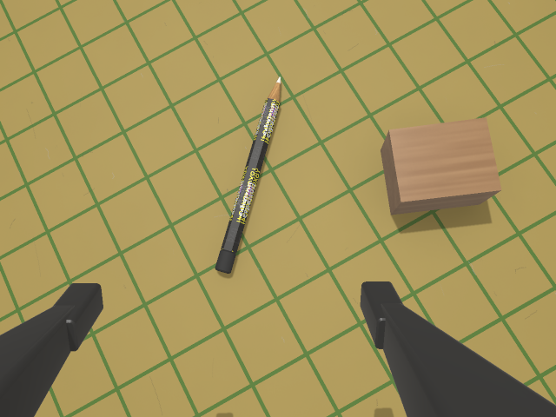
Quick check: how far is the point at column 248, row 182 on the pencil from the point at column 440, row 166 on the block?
Straight line: 12.1 cm.

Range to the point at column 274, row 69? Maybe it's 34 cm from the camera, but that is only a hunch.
I'd say 35.8 cm.

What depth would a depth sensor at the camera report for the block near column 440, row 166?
The camera is 29.5 cm from the block near column 440, row 166.

